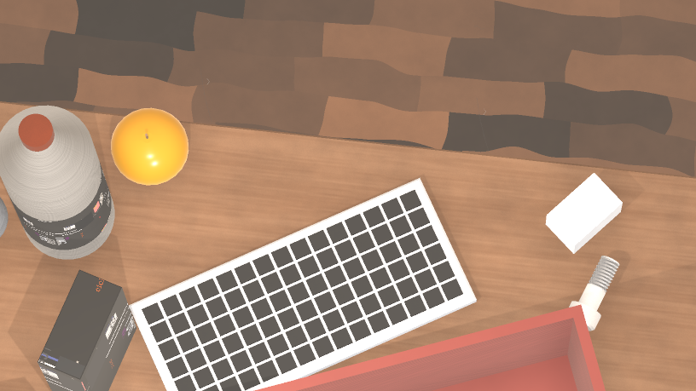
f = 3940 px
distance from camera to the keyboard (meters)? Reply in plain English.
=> The camera is separated from the keyboard by 3.71 m.
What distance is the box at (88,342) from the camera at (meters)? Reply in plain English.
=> The depth of the box at (88,342) is 3.53 m.
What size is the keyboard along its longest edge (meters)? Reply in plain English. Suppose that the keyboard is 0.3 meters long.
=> The true length of the keyboard, not its pixel size, is 0.3 m.
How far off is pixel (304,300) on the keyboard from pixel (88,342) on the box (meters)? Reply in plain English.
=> The straight-line distance between pixel (88,342) on the box and pixel (304,300) on the keyboard is 0.26 m.
